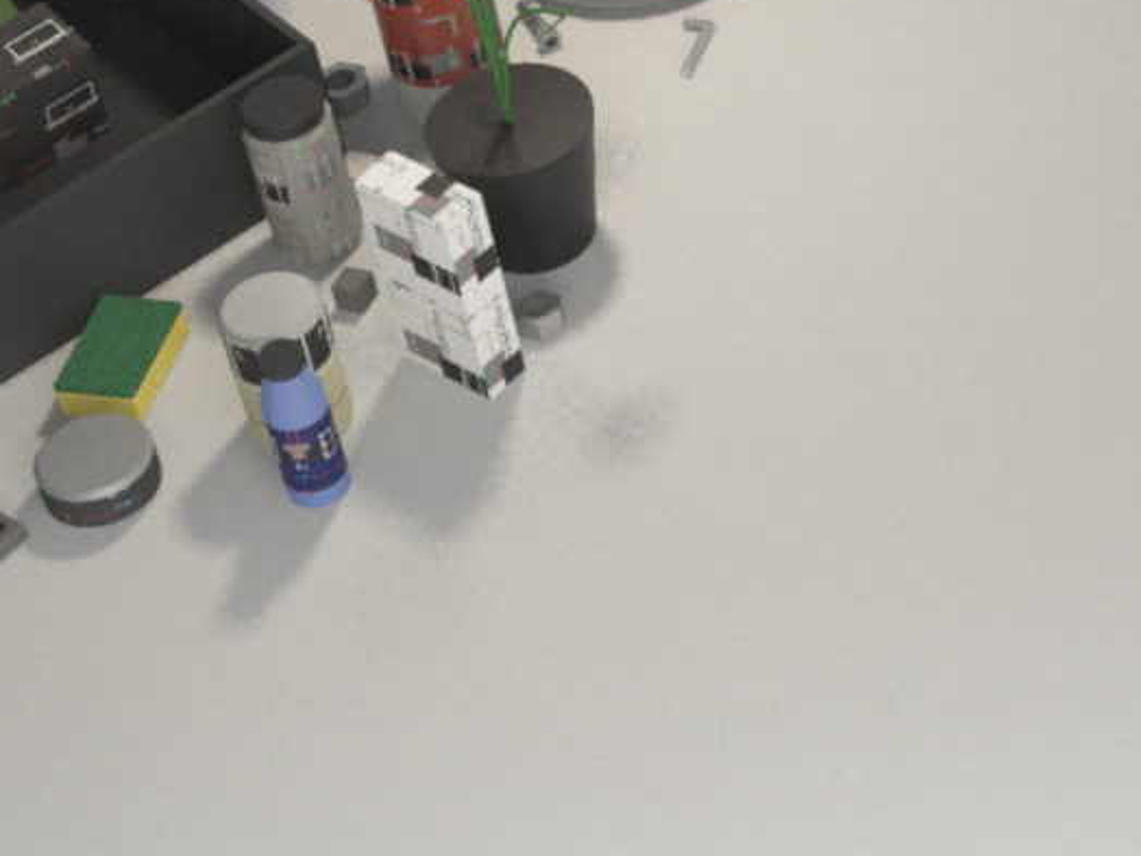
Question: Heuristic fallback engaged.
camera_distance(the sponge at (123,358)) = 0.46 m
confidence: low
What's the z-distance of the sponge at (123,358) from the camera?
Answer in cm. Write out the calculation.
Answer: Actual size: about 7.0 cm
Endpoints: (81, 336), (164, 380)
Size in the image = sqrt((164 - 81)^2 + (380 - 336)^2) = 94 px
Focal length: about 5200 px
Depth = focal length * actual size / size in the image = 5200 * 7.0 / 94 = 387.2 cm
